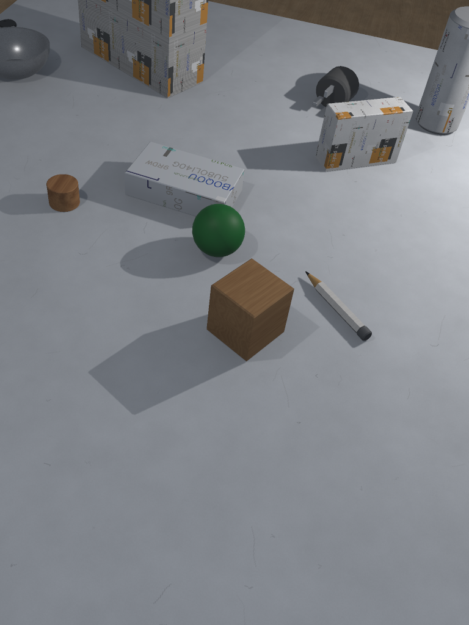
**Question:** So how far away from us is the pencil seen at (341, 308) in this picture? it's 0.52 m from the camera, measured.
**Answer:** The camera is separated from the pencil seen at (341, 308) by 0.52 m.

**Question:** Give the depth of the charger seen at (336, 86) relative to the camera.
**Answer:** The charger seen at (336, 86) sits 0.713 m from the camera.

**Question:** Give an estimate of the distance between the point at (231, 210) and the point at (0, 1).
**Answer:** The distance from the point at (231, 210) to the point at (0, 1) is 1.956 m.

